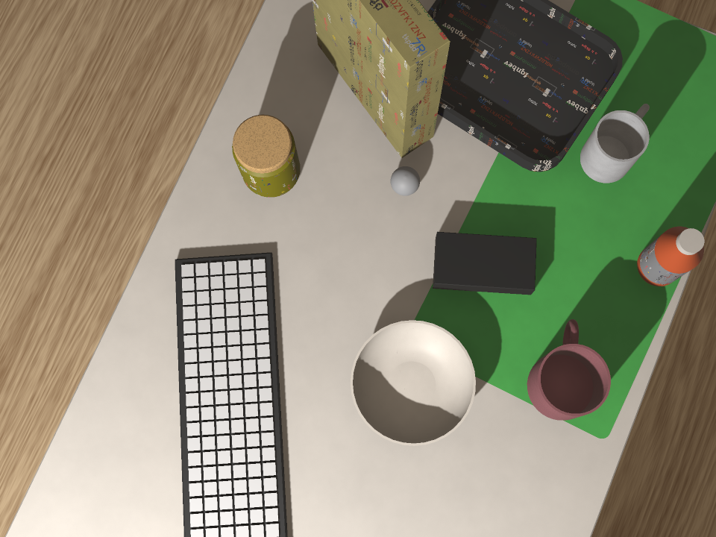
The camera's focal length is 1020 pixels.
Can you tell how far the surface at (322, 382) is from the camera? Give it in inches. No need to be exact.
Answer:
53 inches
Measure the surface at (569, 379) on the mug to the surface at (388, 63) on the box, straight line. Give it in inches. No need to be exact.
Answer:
19 inches
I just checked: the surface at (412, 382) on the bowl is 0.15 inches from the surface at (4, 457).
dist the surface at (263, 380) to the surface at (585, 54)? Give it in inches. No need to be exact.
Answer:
25 inches
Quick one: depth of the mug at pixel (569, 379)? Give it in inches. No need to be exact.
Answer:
52 inches
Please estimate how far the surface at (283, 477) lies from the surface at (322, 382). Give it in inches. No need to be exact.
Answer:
5 inches
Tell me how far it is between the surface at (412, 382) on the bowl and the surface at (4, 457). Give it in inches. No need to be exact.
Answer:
0.15 inches can't be right. It looks like about 44 inches.
